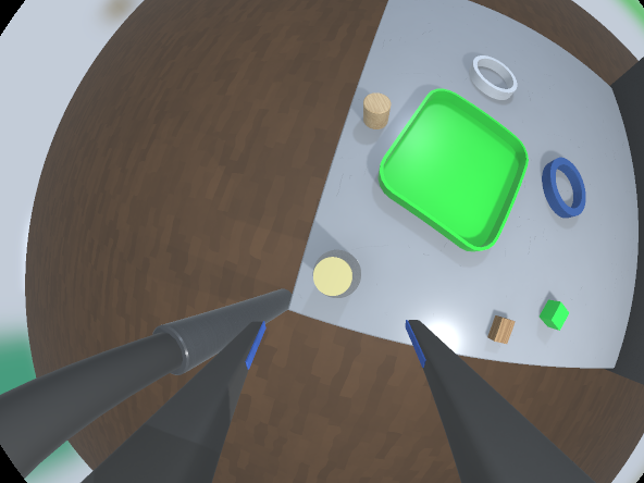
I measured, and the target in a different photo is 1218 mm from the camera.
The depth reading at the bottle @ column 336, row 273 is 183 mm.
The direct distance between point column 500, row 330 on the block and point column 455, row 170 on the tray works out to 232 mm.
